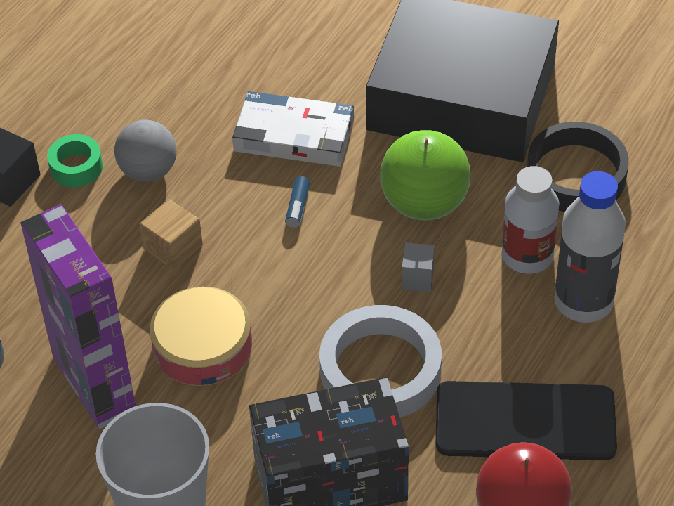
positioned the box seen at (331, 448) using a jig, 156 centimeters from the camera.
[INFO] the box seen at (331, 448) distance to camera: 156 centimeters.
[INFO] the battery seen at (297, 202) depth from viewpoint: 183 centimeters.
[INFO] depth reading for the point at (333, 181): 187 centimeters.
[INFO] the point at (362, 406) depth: 159 centimeters.
